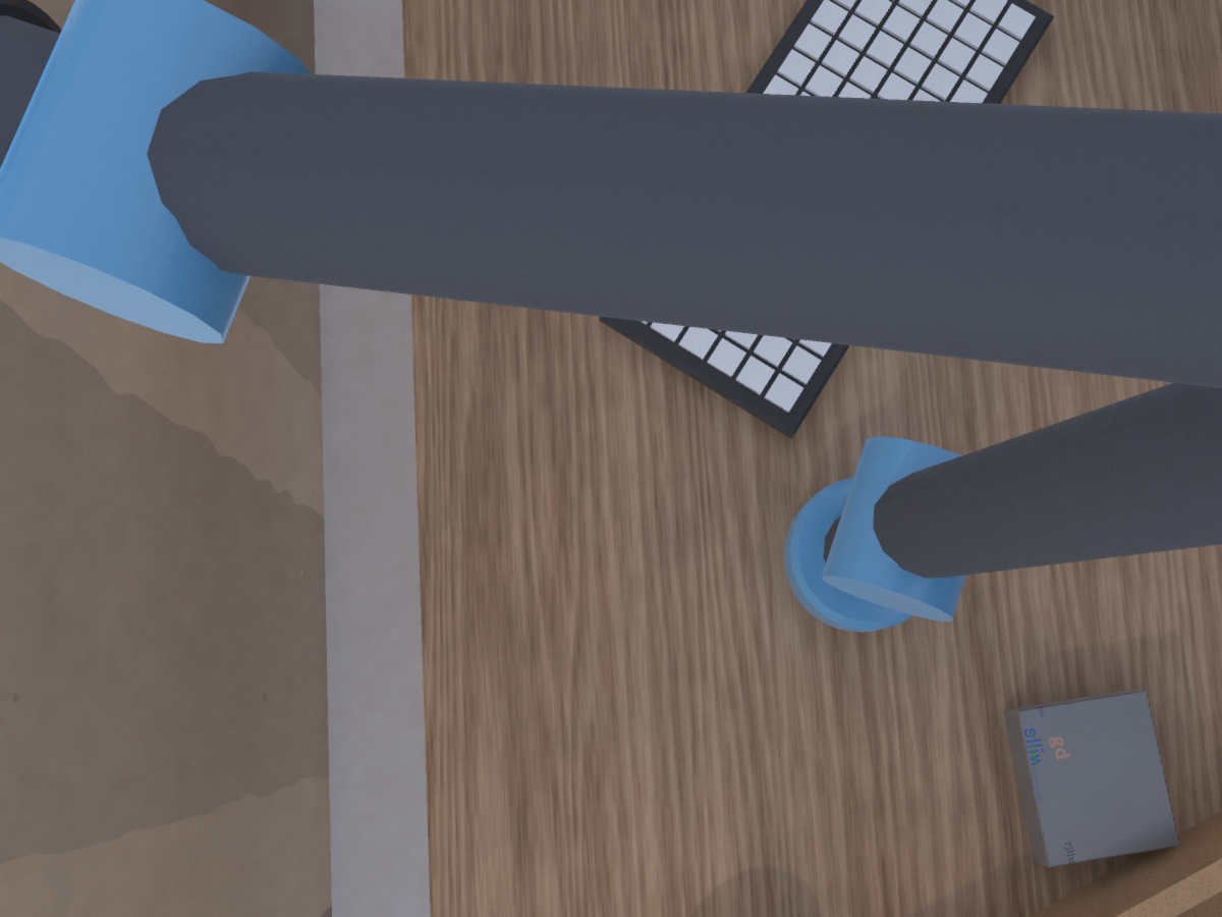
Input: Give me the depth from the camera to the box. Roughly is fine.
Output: 75 cm
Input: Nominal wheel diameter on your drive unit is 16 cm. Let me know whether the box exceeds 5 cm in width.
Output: yes
